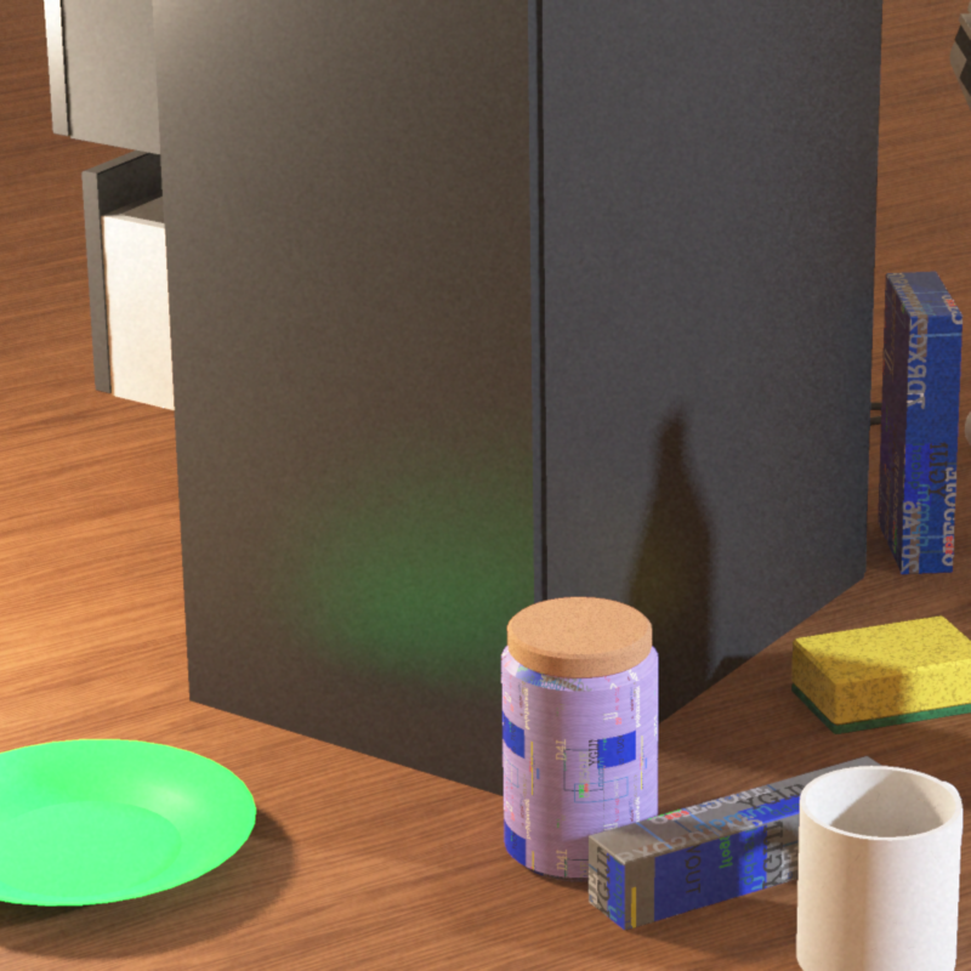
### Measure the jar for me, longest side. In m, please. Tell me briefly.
close to 0.16 m

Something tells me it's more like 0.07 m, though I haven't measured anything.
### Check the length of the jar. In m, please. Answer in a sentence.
I'd say 0.16 m.

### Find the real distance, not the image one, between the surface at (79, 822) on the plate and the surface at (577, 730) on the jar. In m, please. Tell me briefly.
approx 0.31 m

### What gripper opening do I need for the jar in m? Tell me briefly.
Around 0.09 m, I'd say.

